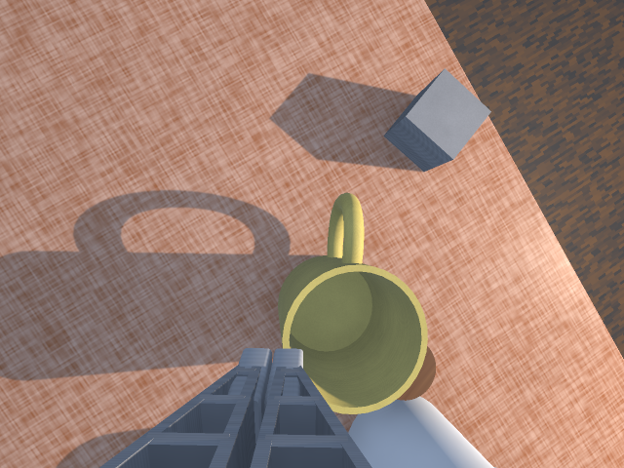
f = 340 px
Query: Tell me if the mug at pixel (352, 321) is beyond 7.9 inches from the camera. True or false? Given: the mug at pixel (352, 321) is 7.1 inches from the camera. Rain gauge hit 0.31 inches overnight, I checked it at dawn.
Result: False.
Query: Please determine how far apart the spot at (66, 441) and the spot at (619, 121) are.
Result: 55.3 inches.
